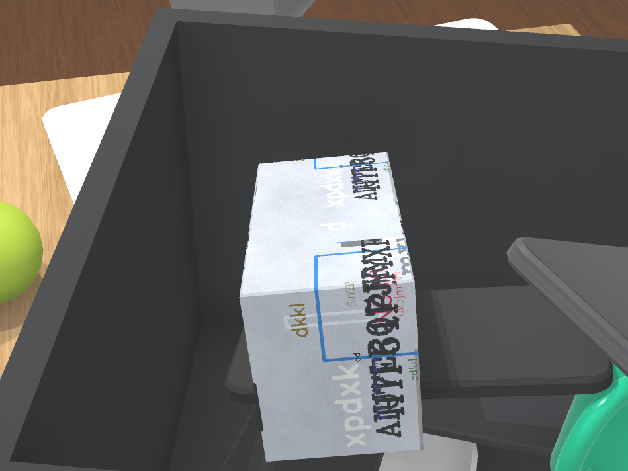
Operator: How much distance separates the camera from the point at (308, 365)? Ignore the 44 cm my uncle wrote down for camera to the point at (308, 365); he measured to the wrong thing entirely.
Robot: 31.8 cm.
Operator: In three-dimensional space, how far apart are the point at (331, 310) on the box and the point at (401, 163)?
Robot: 16.3 cm.
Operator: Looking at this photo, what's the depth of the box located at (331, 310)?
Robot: 30.7 cm.
